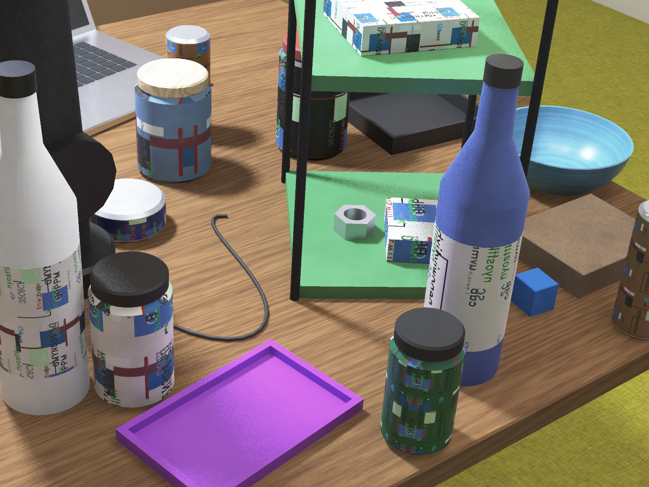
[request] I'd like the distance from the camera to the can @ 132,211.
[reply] 115.6 centimetres
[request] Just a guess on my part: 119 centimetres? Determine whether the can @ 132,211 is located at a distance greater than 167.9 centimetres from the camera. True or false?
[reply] false
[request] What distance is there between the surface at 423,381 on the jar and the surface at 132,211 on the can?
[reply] 42.3 centimetres
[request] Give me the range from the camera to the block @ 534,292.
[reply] 108.1 centimetres
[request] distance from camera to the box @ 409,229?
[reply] 114.1 centimetres
